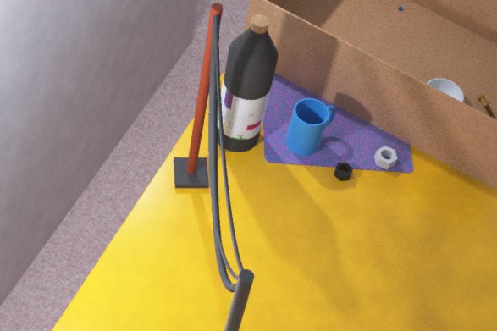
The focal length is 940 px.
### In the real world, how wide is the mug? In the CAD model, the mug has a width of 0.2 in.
It looks closer to 0.2 ft, so I'd double-check that 0.2 in.

